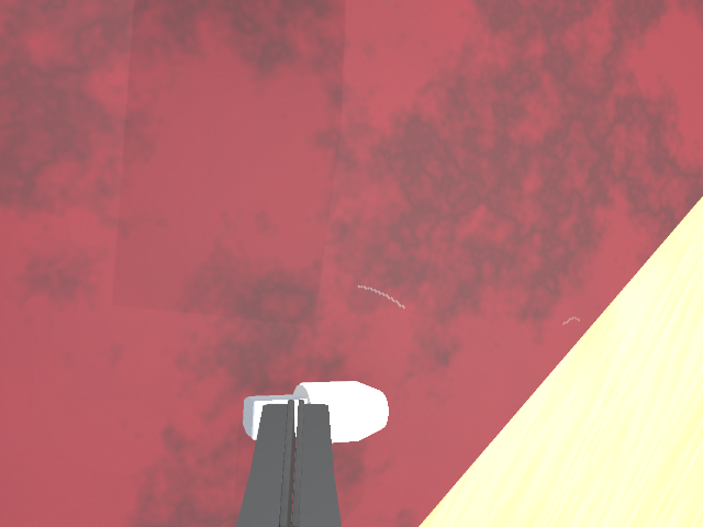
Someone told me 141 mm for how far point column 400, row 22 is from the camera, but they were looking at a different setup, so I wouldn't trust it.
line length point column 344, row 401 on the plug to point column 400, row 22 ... 88 mm
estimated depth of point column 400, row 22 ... 161 mm
